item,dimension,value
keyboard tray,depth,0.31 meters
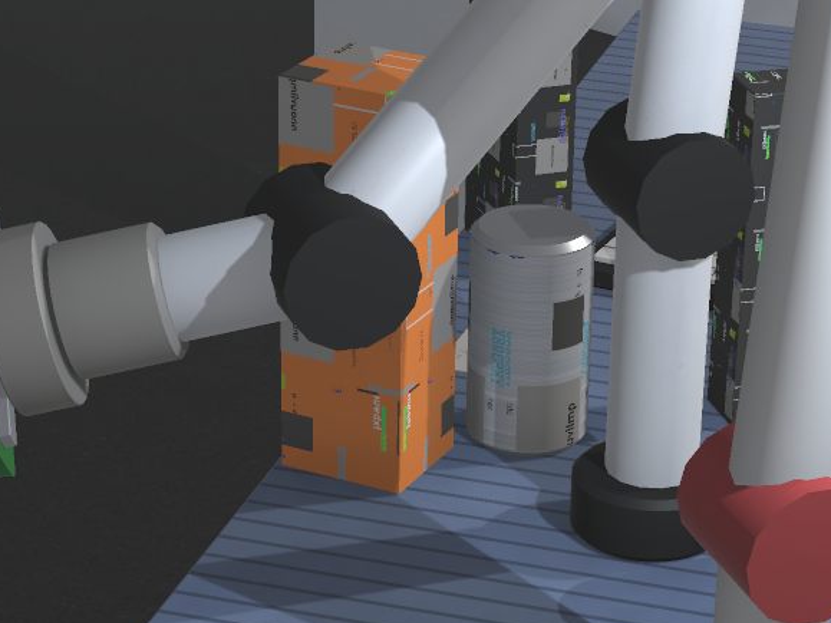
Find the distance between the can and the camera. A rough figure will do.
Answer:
about 1.5 meters
